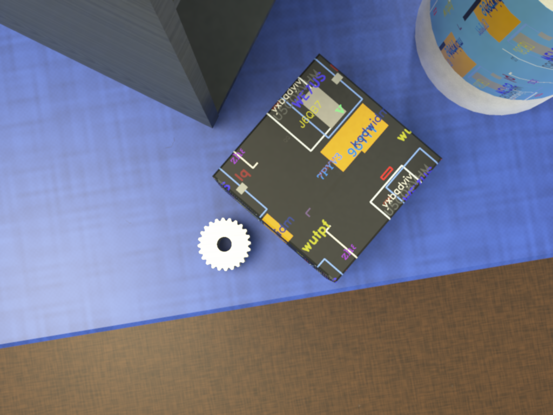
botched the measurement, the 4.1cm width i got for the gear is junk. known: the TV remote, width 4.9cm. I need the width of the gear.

2.1cm

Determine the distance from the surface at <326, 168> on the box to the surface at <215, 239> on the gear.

6.9cm

